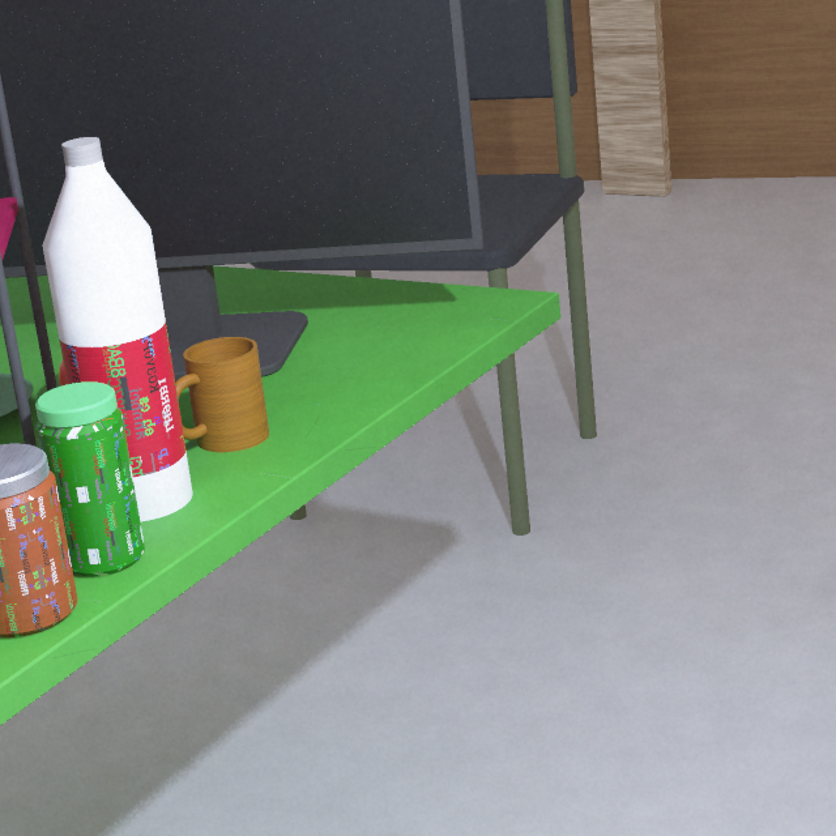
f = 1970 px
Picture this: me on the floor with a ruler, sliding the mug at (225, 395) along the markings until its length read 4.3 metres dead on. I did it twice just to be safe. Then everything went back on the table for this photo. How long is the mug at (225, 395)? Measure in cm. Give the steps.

4.3 metres can't be right, so I'll go by the picture.
Depth: about 175.2 cm
Opposite edges: (212, 340), (228, 451)
Apparent size = sqrt((228 - 212)^2 + (451 - 340)^2) = 112 px
True size = depth * apparent size / focal length = 175.2 * 112 / 1970 = 10.0 cm
